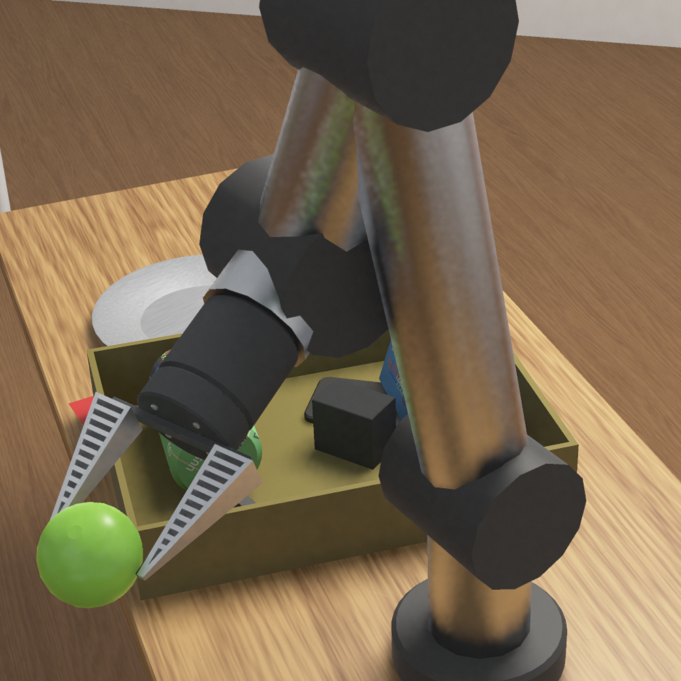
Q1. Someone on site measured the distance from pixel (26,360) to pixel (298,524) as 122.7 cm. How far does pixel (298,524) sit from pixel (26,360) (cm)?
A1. 122.7 cm

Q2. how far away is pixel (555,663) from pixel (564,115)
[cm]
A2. 201.7 cm

